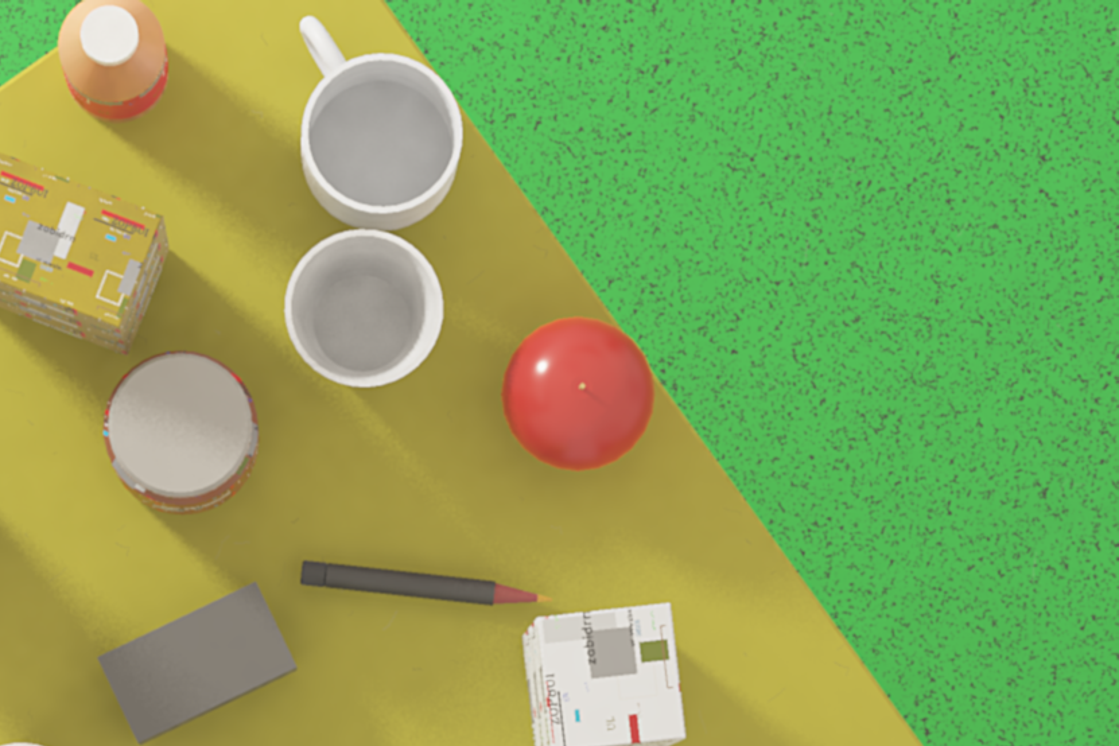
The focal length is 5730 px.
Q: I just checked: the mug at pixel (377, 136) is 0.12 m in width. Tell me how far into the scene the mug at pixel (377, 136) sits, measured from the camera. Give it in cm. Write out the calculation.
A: True span ≈ 12.0 cm (from the question)
Edges: (303, 124), (459, 122)
Span in pixels = √((459 - 303)² + (124 - 122)²) = 156 px
Distance = focal length × true span / span in pixels = 5730 × 12.0 / 156 = 440.8 cm
